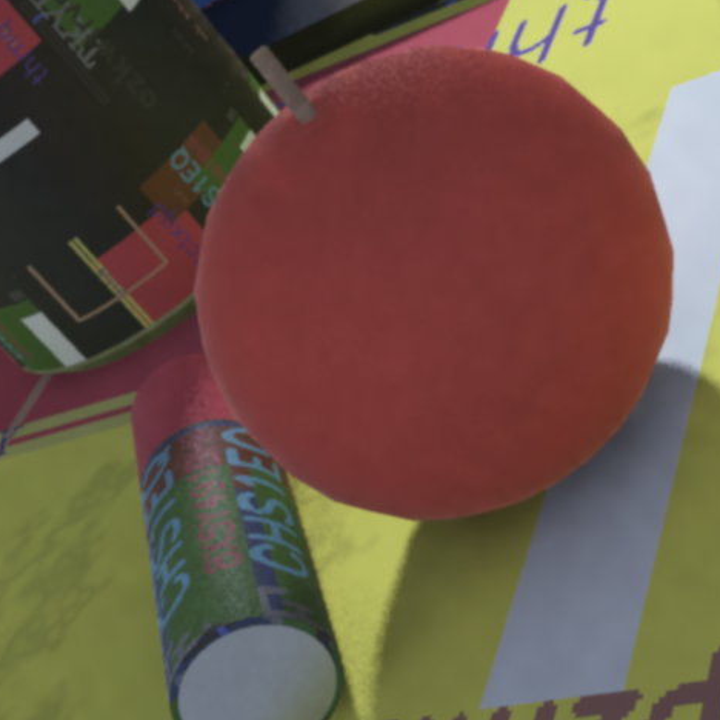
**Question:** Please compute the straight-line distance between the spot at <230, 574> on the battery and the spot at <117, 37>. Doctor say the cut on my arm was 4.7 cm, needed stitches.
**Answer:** 12.7 cm

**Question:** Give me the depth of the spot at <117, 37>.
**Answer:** 29.6 cm

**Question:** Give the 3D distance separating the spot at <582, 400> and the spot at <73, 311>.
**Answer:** 14.6 cm

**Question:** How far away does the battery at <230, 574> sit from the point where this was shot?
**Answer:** 20.5 cm

